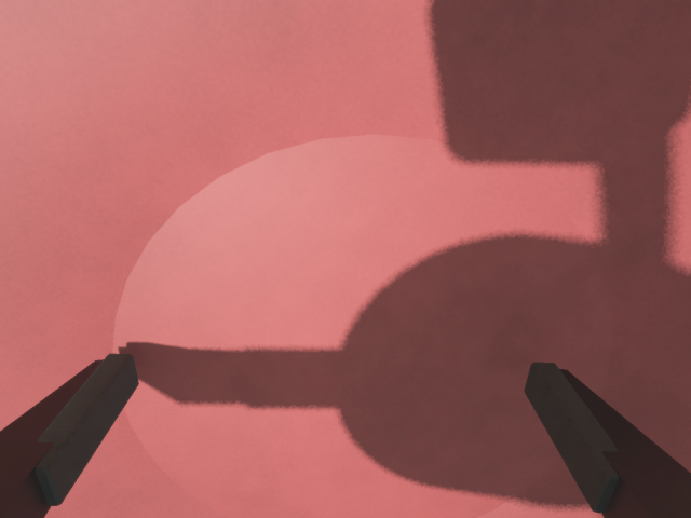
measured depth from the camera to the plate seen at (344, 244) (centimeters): 10
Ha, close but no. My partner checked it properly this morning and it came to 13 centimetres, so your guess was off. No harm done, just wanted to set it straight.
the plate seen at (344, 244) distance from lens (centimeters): 13
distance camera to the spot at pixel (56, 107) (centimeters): 10
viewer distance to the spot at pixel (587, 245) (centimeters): 13
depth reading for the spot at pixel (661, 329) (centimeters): 14
